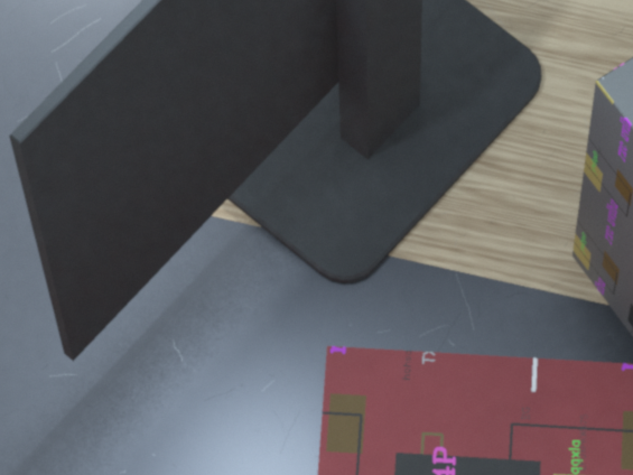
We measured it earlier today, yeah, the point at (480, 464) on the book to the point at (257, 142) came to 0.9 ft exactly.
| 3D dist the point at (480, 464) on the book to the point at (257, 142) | 0.9 ft. |
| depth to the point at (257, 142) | 7.8 ft. |
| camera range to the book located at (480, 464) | 7.9 ft. |
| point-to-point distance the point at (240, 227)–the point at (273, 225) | 0.1 ft. |
